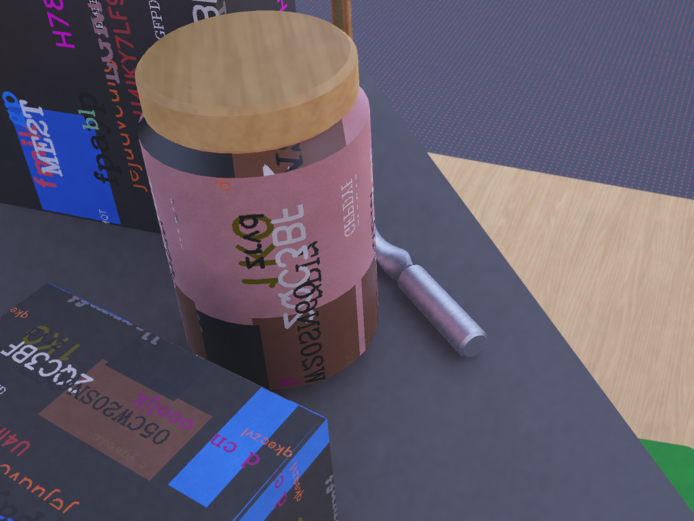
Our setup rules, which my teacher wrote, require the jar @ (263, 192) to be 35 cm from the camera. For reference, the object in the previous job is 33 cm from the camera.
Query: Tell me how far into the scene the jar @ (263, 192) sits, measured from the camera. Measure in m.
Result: 0.248 m.
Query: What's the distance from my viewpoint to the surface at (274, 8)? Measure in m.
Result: 0.342 m.
